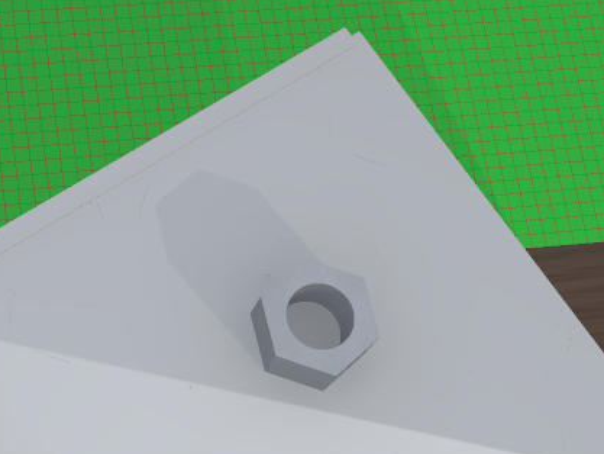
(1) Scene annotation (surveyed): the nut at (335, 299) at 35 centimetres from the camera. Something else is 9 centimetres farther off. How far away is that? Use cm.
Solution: 44
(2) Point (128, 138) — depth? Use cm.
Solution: 125.7
